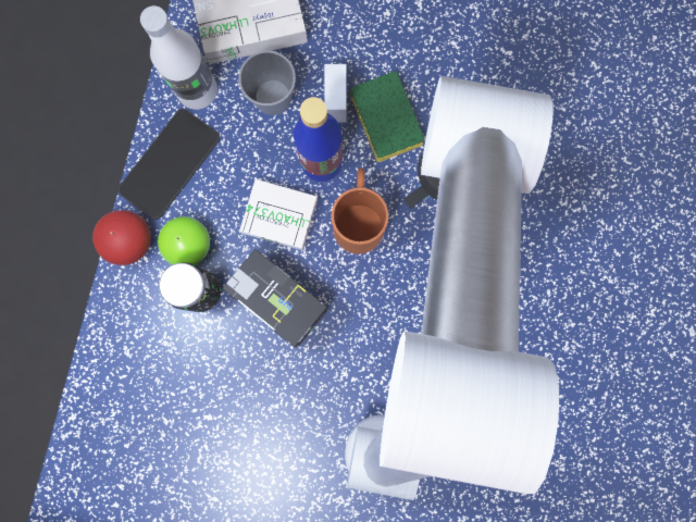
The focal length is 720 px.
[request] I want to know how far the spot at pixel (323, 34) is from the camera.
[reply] The spot at pixel (323, 34) sits about 104.9 cm away.
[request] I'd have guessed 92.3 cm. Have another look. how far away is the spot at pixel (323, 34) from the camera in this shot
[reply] I'd estimate 104.9 cm.
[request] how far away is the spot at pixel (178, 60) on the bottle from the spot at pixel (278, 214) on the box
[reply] That's roughly 24.2 cm.
